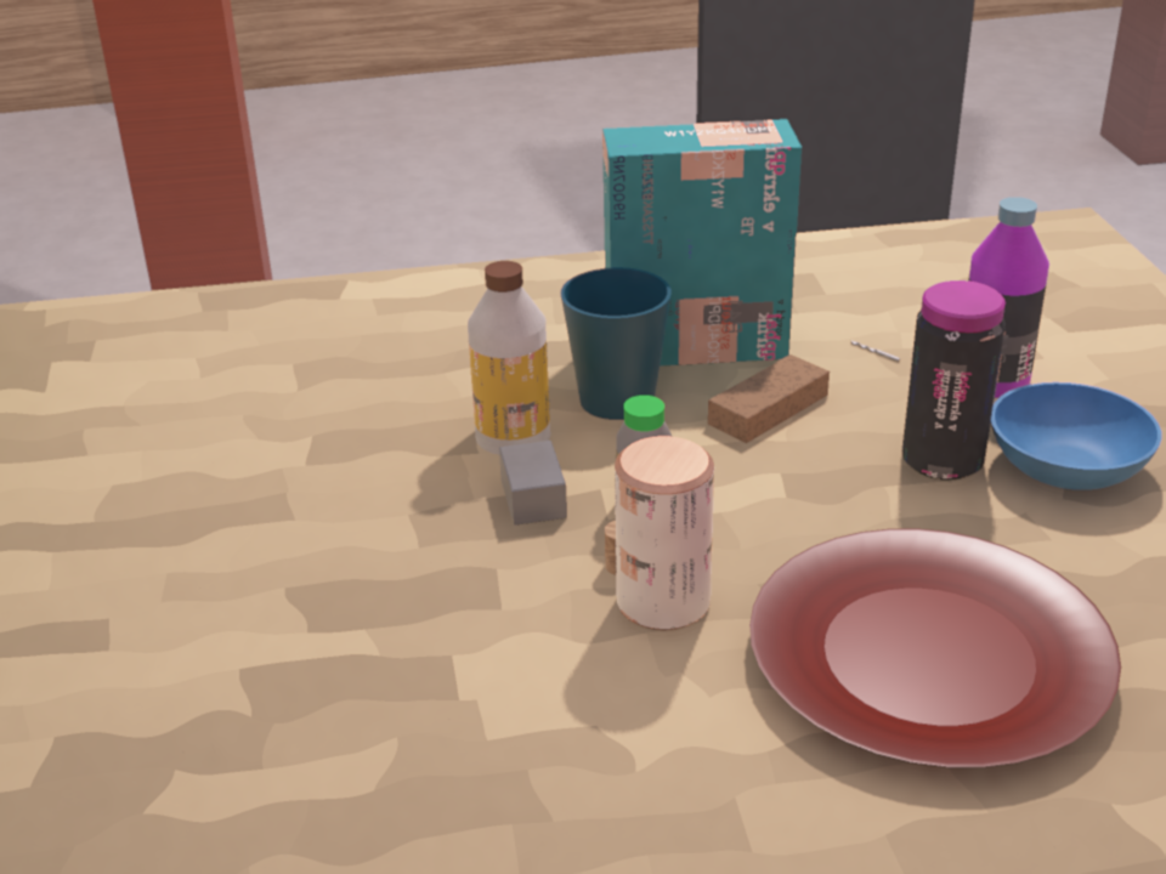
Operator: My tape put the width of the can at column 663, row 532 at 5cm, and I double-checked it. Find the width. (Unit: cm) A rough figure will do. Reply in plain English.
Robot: 5cm wide.
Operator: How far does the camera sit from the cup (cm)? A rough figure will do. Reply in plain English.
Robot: 94cm.
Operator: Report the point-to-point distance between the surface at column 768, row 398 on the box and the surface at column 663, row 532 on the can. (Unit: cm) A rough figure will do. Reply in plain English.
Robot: It comes to 23cm.
